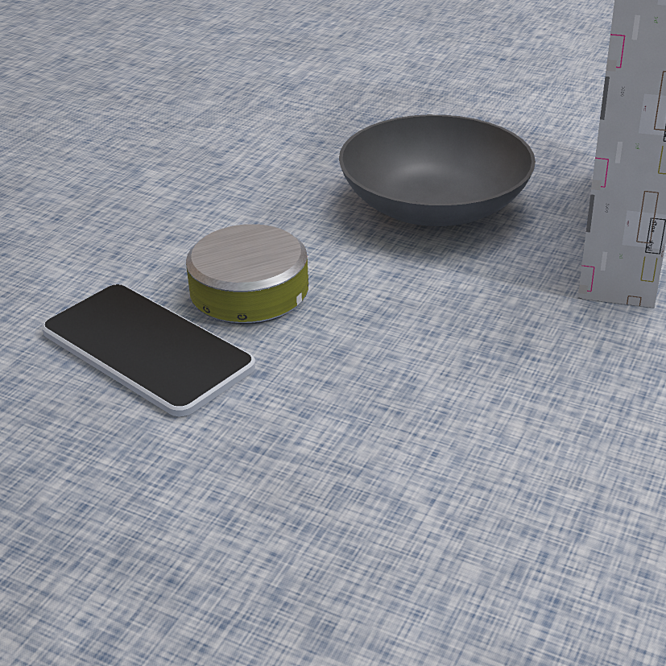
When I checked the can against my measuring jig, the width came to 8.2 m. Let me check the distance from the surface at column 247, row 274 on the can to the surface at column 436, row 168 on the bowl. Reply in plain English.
Roughly 25 cm.
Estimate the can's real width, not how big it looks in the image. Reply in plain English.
It looks closer to 8.2 cm, so I'd double-check that 8.2 m.
